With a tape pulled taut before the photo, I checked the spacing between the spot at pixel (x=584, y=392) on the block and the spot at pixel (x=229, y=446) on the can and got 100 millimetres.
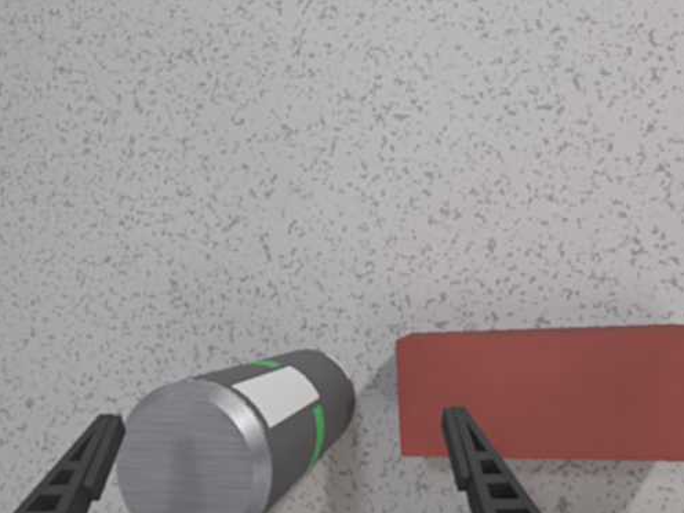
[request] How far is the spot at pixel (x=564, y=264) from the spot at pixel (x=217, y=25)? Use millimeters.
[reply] 183 millimetres
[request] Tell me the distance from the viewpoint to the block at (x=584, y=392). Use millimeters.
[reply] 150 millimetres
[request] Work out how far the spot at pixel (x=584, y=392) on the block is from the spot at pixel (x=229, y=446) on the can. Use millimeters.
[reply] 100 millimetres
